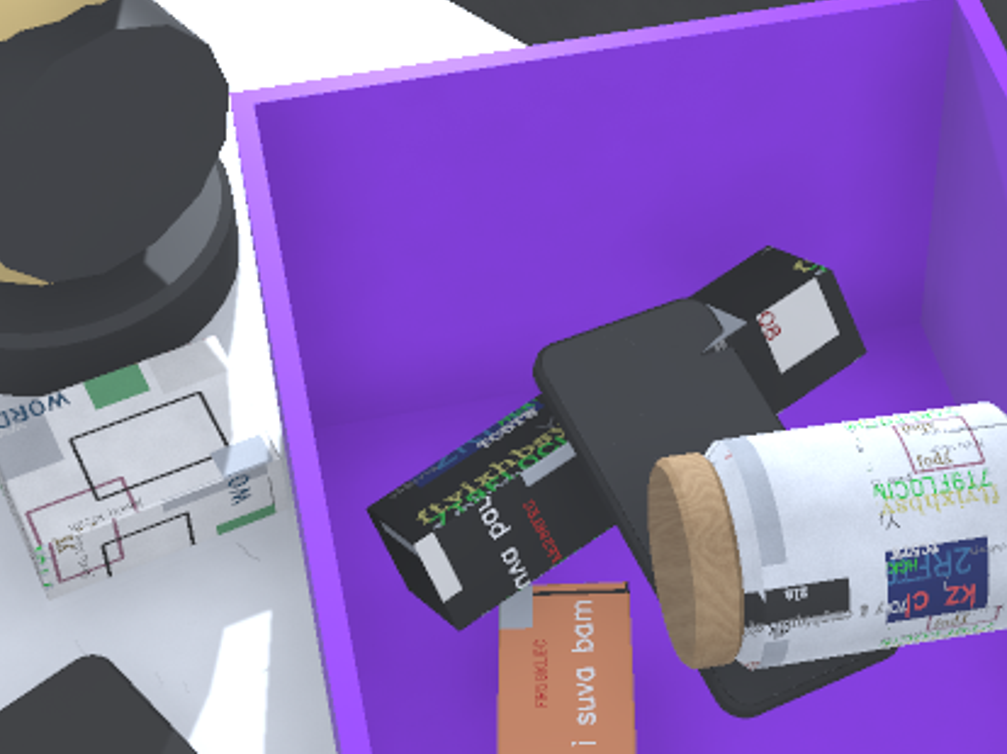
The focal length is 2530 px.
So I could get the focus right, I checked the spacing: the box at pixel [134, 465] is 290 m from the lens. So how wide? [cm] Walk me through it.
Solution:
290 m can't be right, so I'll go by the picture.
Depth ≈ 91.5 cm
Edges: (14, 510), (257, 416)
Apparent size = sqrt((257 - 14)^2 + (510 - 416)^2) = 261 px
Actual size = depth * apparent size / focal length = 91.5 * 261 / 2530 = 9.4 cm
